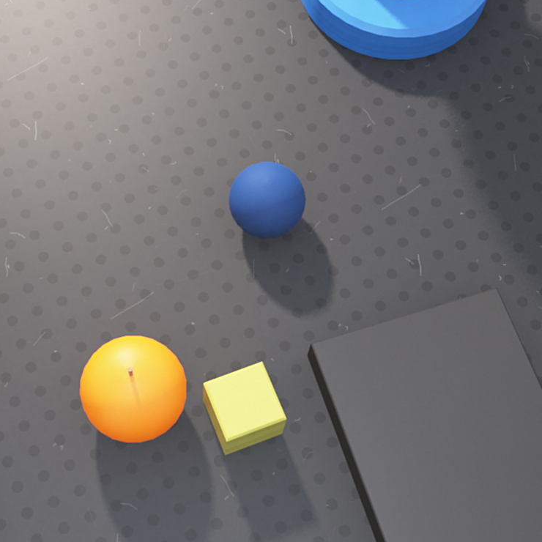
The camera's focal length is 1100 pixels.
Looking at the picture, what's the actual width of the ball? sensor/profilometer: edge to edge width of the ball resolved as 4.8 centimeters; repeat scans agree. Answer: 4.8 centimeters
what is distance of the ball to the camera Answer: 69 centimeters
